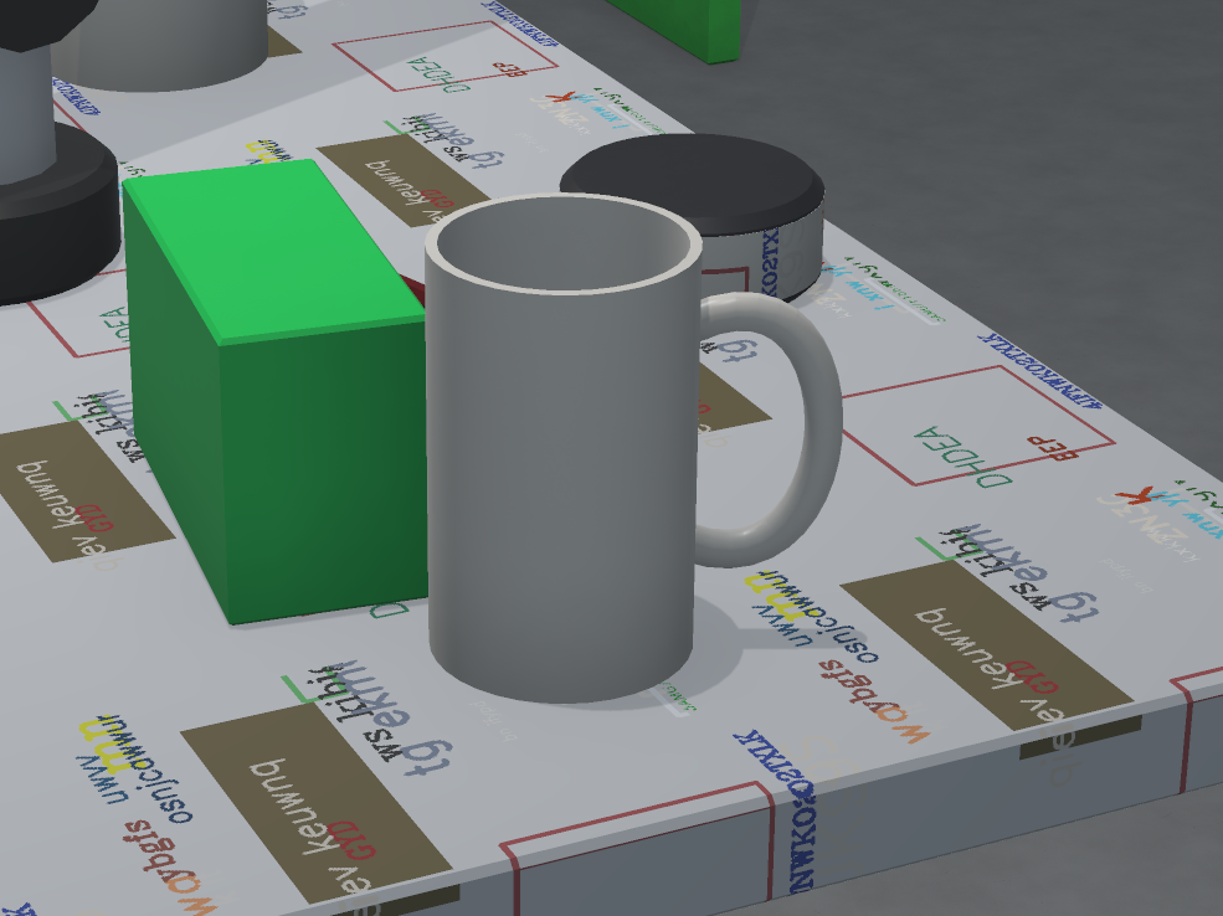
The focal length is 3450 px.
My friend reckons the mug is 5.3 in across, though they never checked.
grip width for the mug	4.1 in.
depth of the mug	32.8 in.
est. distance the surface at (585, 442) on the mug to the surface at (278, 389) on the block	3.5 in.
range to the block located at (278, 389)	34.5 in.
